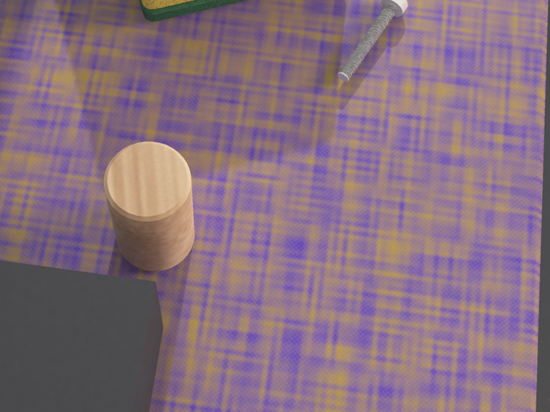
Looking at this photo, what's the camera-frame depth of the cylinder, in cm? 27.7
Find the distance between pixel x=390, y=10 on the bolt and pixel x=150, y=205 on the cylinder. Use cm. 11
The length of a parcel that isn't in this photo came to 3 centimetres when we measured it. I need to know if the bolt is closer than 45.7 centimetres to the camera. yes
